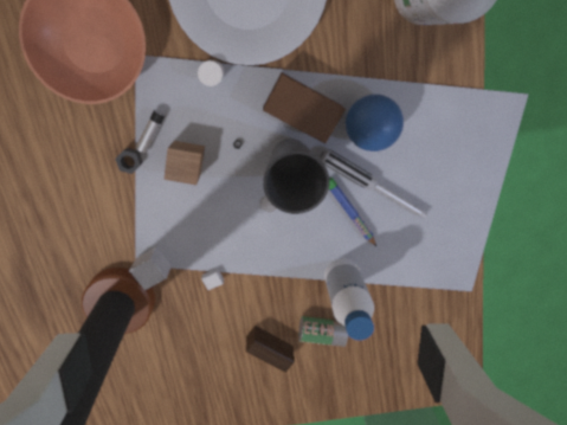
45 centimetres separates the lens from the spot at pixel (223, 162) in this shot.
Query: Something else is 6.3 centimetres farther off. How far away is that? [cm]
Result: 51.3
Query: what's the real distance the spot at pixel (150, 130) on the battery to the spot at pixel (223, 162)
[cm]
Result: 7.8
